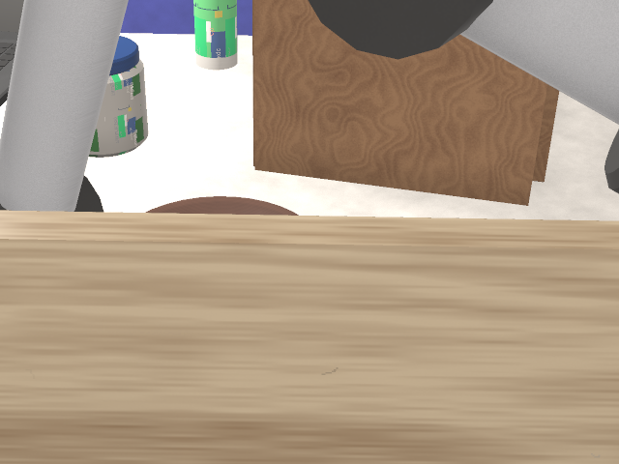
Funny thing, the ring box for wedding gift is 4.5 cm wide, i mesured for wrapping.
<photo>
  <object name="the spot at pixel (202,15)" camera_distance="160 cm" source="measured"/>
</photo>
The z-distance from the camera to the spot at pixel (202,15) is 160 cm.
